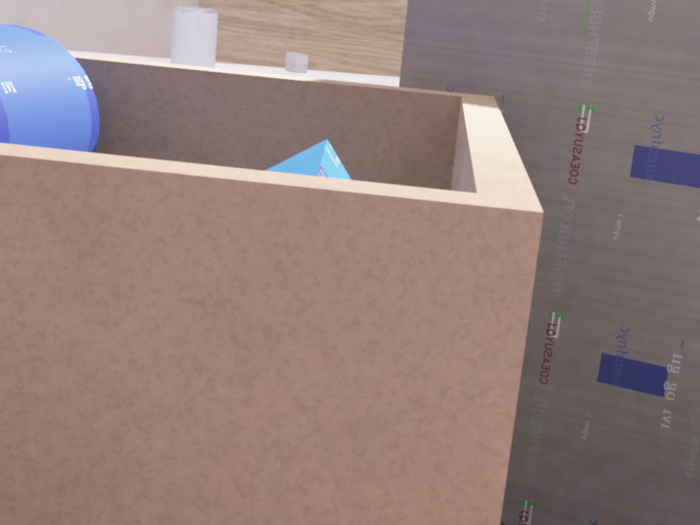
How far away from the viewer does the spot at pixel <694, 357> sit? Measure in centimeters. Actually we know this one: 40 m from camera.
40 m can't be right. It looks like about 40cm.
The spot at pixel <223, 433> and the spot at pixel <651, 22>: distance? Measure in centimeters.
They're about 23.9cm apart.
